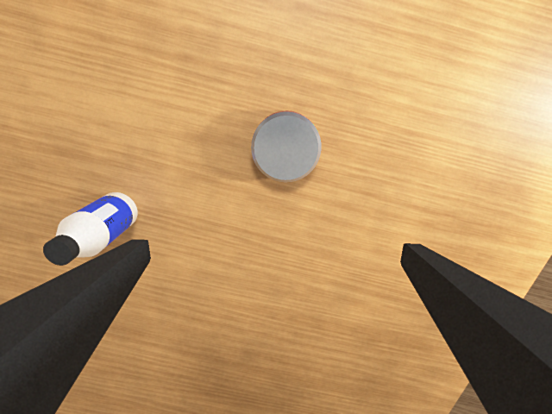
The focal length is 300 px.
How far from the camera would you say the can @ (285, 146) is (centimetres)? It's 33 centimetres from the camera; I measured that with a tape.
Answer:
33 centimetres.
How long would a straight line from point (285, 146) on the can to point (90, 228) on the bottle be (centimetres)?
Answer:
Around 22 centimetres.
